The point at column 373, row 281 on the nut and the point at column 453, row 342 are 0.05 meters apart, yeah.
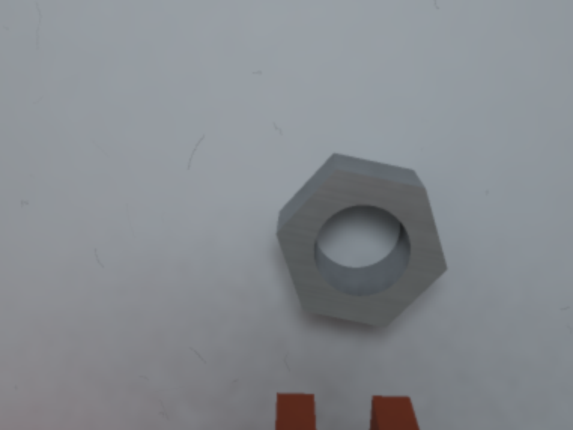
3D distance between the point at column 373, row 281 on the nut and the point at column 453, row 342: 0.05 meters
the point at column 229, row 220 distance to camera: 0.25 meters
